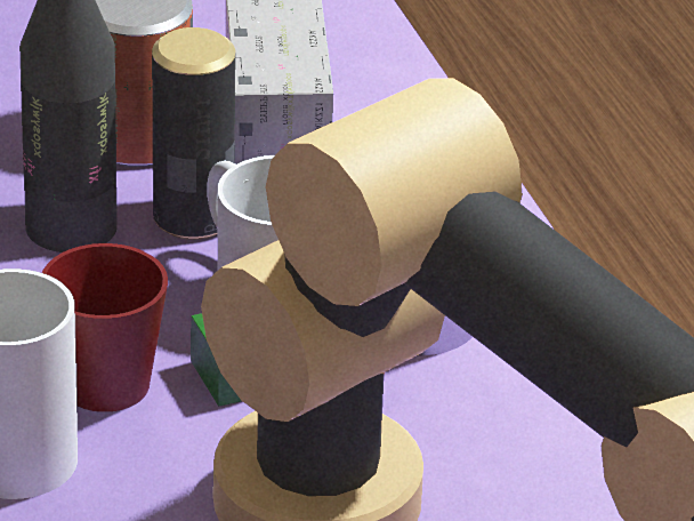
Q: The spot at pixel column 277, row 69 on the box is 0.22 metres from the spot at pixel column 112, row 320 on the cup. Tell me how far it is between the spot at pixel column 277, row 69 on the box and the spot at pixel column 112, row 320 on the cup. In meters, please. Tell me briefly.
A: 0.22 metres
